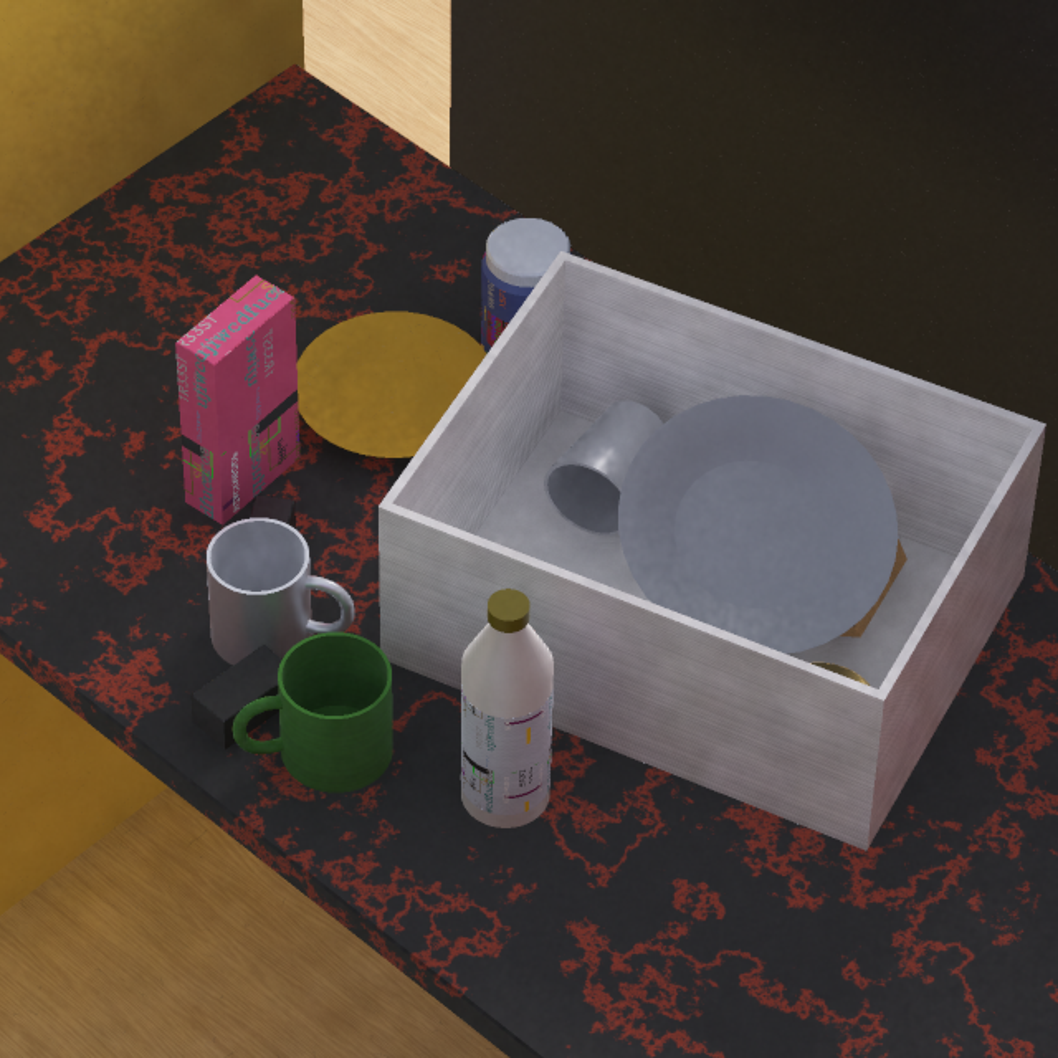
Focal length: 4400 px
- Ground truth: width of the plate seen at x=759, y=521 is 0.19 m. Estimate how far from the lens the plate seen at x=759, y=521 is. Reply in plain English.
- 3 m.
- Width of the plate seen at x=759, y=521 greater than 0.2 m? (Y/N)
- N
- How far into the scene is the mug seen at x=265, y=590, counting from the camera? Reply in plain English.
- 3.07 m from the camera.
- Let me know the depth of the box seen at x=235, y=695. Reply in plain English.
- The depth is 2.97 m.
